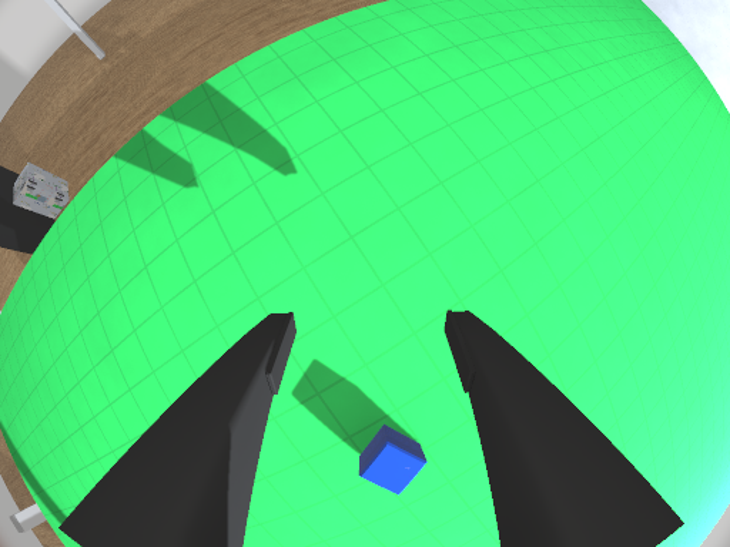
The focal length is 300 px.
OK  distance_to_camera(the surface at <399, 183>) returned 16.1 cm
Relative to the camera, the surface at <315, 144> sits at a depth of 16.4 cm.
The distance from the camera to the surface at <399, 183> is 16.1 cm.
